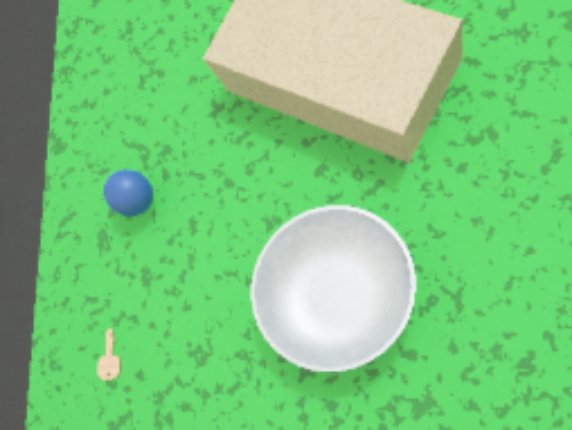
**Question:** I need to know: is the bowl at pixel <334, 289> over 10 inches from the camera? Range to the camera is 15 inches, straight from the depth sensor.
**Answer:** Yes.

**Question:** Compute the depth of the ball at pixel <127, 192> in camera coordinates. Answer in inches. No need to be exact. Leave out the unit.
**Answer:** 17

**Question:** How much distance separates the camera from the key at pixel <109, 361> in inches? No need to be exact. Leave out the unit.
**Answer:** 17

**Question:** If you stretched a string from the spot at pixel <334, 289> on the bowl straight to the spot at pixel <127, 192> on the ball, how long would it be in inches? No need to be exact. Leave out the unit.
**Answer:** 7

